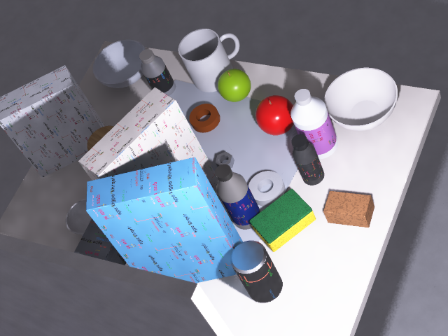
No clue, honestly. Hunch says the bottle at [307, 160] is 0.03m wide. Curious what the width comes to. 0.04m.
